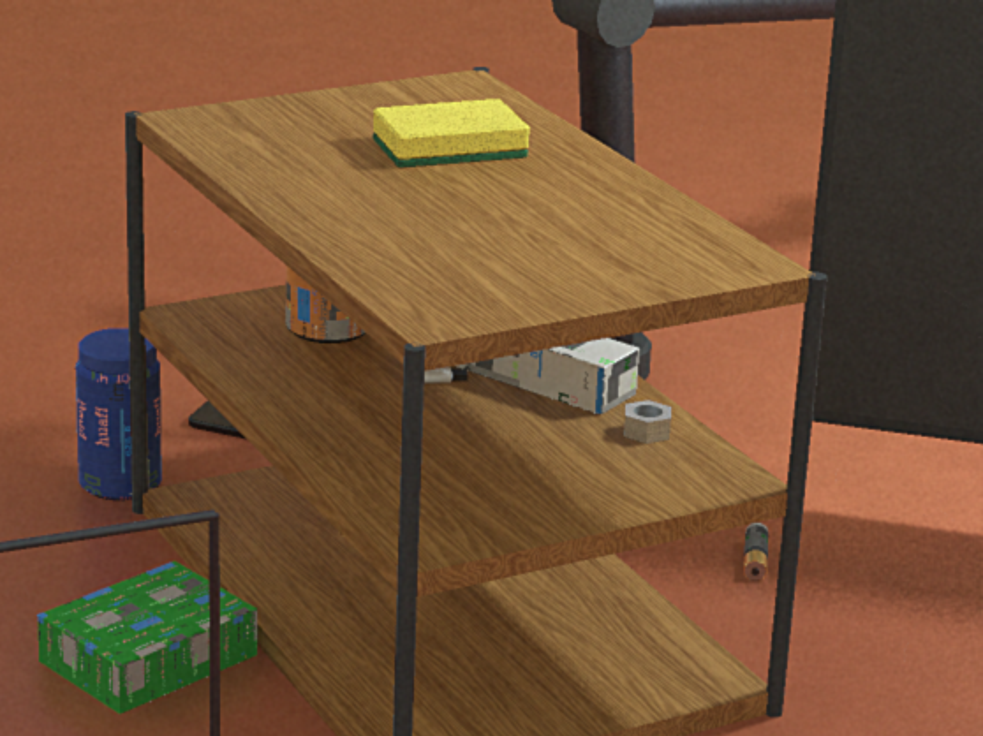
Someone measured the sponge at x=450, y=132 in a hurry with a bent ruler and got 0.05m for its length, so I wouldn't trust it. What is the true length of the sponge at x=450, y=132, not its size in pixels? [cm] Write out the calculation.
Depth ≈ 193.9 cm
Opposite edges: (374, 139), (527, 127)
Apparent span = √((527 - 374)² + (139 - 127)²) = 153 px
Focal length ≈ 2680 px
Real span = depth × apparent span / focal length = 193.9 × 153 / 2680 = 11.1 cm
